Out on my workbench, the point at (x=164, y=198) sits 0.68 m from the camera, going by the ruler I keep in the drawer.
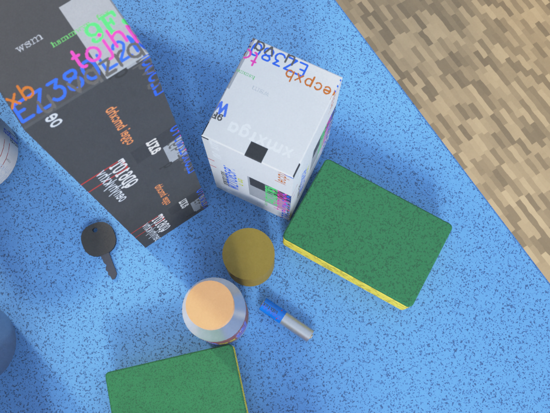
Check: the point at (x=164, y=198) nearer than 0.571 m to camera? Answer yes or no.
No

